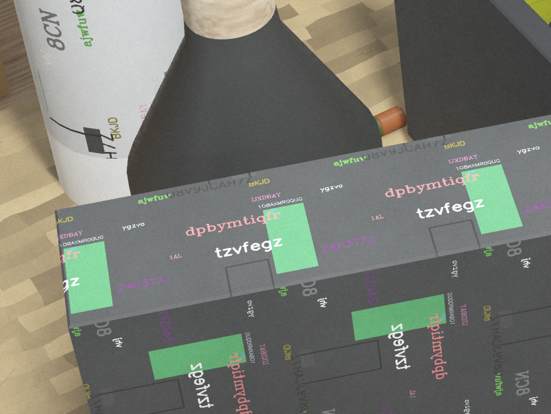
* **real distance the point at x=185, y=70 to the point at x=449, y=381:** 13.6 cm.
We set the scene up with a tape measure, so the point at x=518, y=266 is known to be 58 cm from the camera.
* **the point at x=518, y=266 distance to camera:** 58 cm.
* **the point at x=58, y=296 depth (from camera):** 96.2 cm.
